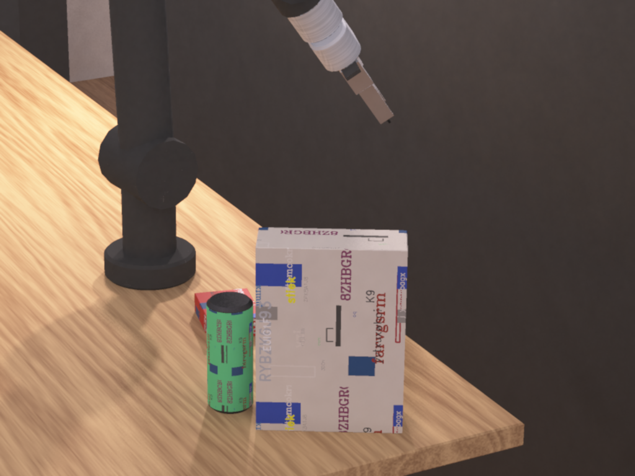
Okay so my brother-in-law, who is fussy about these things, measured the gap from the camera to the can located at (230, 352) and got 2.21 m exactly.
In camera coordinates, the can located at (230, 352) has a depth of 2.21 m.
